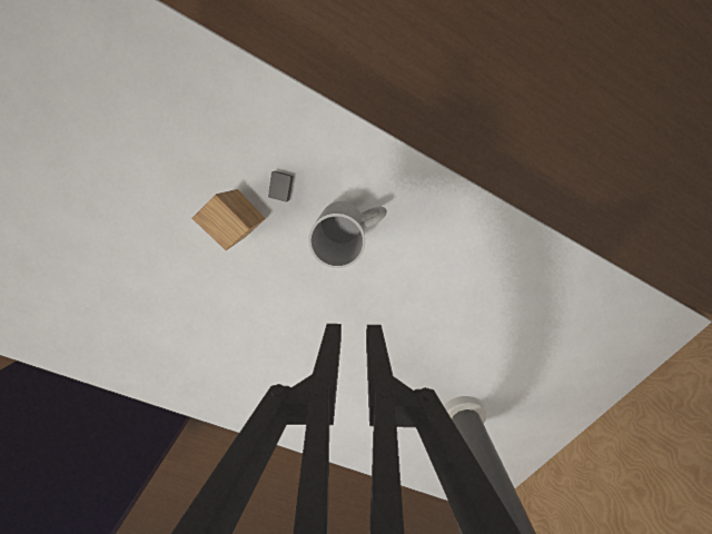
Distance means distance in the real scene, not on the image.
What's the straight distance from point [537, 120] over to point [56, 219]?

160.6 cm.

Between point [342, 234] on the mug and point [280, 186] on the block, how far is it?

11.5 cm.

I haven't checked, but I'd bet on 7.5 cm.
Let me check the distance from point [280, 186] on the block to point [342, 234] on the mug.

11.5 cm.

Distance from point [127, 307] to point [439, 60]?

135.6 cm.

